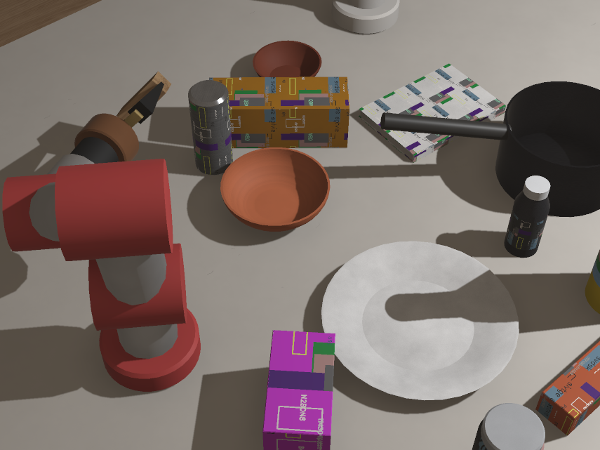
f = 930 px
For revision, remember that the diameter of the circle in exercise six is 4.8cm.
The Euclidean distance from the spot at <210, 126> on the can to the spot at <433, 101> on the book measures 35.7cm.
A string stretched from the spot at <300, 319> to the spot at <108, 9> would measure 72cm.
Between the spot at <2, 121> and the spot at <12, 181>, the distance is 34.7cm.
